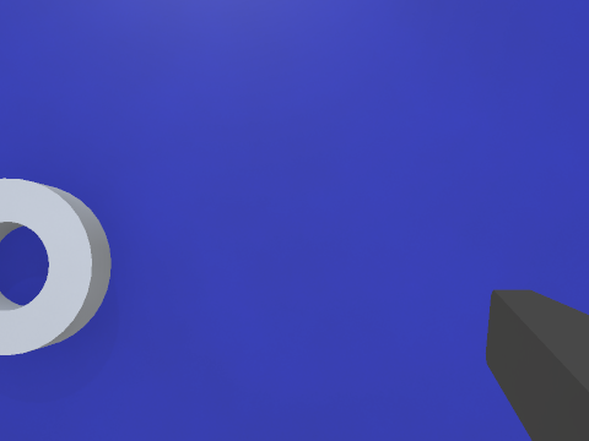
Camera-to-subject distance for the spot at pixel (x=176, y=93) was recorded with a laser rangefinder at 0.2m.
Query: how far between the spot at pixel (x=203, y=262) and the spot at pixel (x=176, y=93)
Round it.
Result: Straight line: 0.06m.
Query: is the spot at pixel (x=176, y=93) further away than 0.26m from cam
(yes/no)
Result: no
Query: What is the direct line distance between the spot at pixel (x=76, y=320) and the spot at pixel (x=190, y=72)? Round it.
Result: I get 0.09m.
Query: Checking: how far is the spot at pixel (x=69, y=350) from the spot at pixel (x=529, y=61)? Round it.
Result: Straight line: 0.17m.
